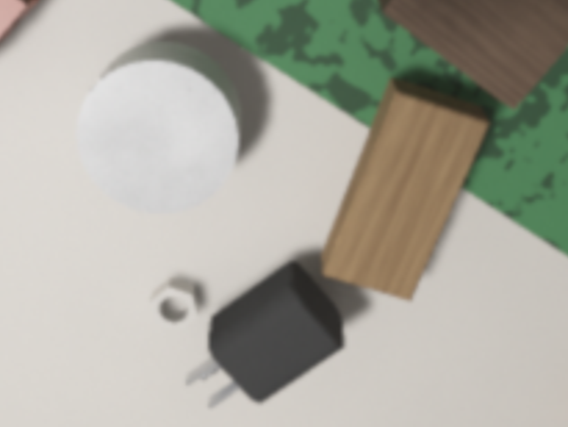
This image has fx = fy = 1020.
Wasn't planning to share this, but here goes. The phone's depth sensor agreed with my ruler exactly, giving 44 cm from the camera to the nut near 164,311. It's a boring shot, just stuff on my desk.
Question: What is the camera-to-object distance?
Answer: You said it's 44 cm.

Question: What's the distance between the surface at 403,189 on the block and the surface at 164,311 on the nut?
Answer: I get 11.9 cm.

